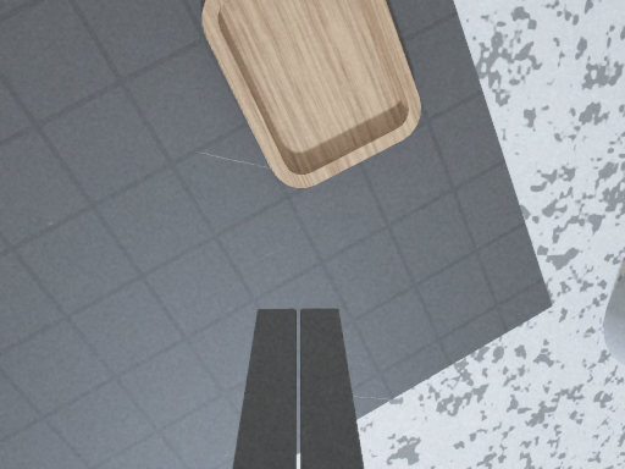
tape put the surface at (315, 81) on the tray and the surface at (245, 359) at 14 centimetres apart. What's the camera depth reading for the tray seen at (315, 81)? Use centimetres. 21.4
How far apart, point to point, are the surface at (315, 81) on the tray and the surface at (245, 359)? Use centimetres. 14
